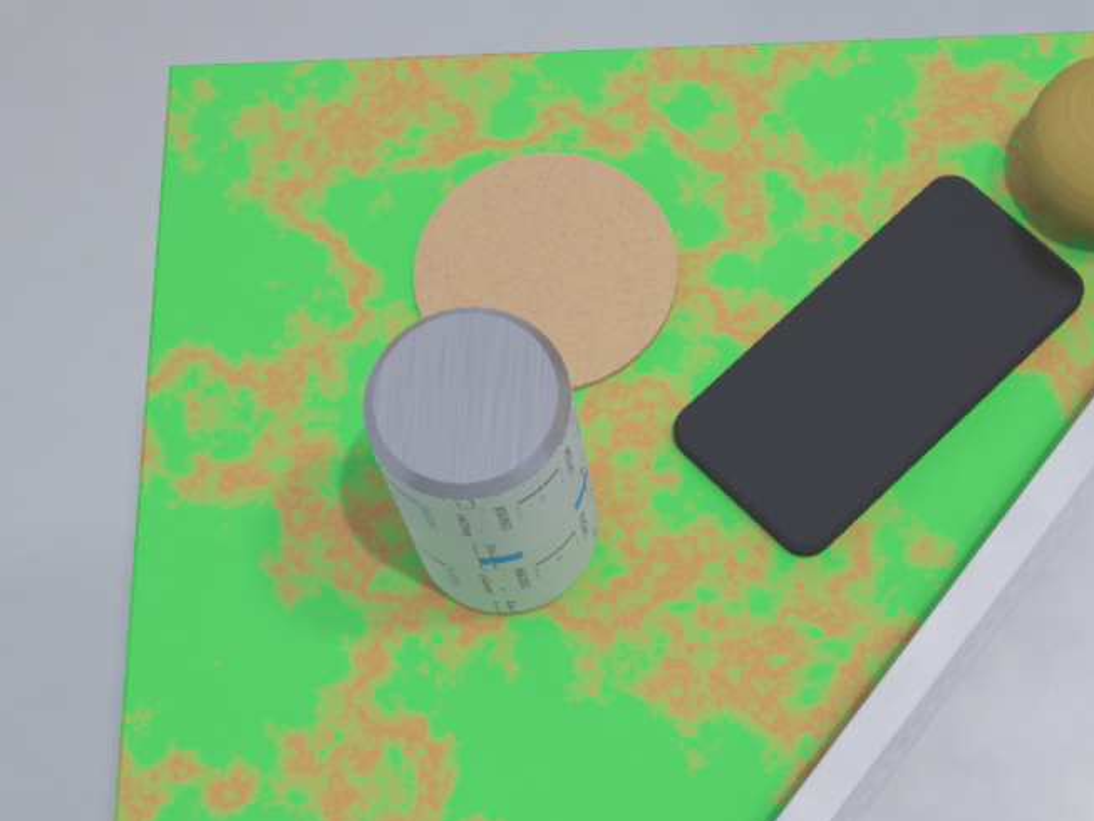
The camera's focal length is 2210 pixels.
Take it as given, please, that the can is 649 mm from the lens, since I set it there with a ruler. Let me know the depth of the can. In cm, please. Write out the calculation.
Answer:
Depth = 64.9 cm, as given
Answer: 64.9 cm
